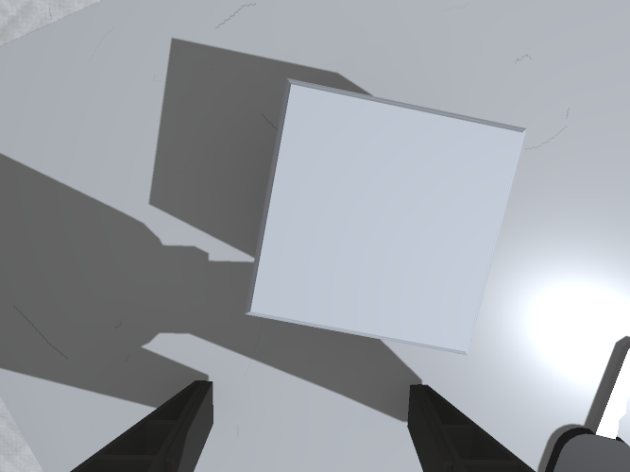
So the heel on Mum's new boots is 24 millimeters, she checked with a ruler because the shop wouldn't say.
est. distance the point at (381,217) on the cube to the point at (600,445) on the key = 117 millimeters.
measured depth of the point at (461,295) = 80 millimeters.
